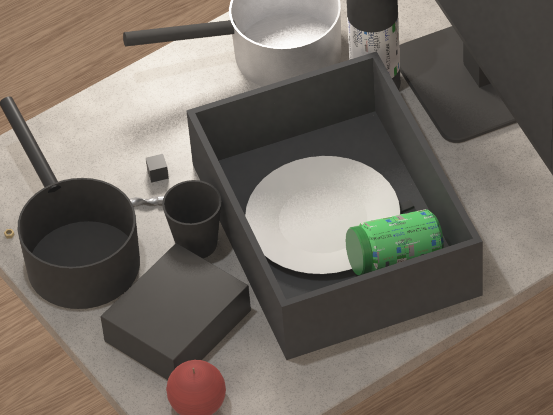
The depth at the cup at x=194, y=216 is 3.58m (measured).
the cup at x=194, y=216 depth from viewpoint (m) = 3.58
